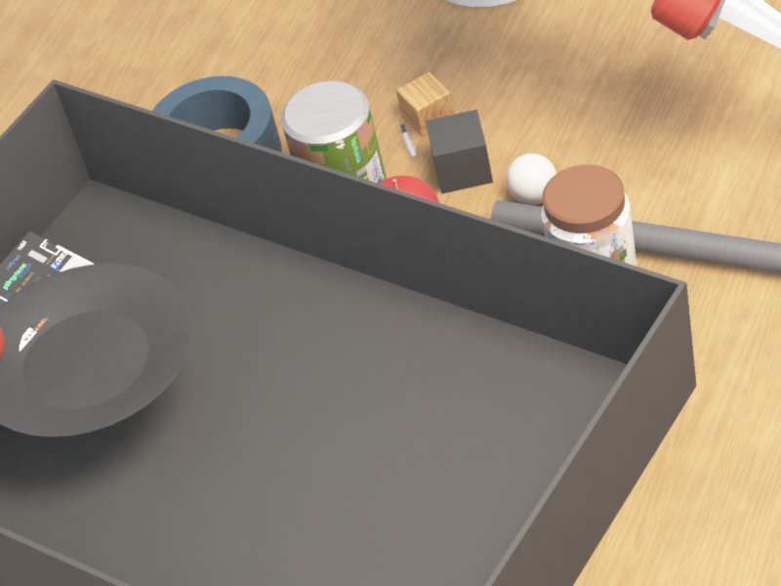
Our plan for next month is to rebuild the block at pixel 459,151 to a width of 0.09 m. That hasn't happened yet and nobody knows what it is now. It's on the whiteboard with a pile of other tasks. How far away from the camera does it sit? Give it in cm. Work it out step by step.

True size ≈ 4.4 cm
Edges: (434, 157), (485, 145)
Size in pixels = sqrt((485 - 434)^2 + (157 - 145)^2) = 52 px
Focal length ≈ 2140 px
Depth = focal length * true size / size in pixels = 2140 * 4.4 / 52 = 181.1 cm
